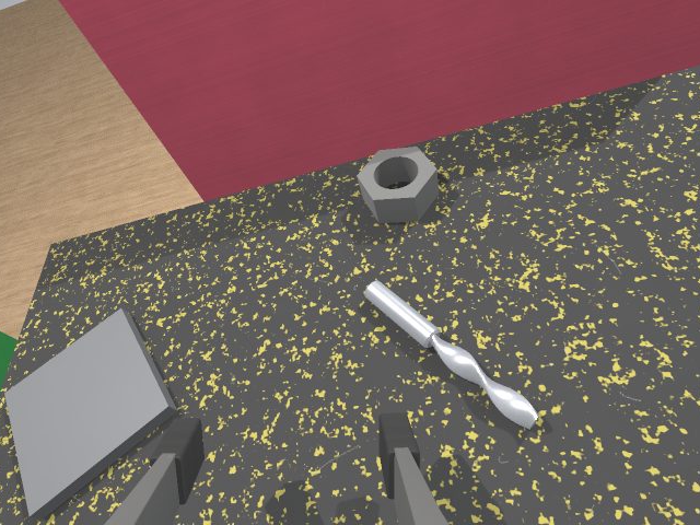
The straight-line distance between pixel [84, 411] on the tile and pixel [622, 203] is 0.29 m.
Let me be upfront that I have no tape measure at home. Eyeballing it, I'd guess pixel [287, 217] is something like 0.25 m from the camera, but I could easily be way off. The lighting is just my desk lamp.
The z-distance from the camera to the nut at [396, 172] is 0.261 m.
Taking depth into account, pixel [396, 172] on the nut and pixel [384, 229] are 0.037 m apart.
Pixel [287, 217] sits 0.272 m from the camera.
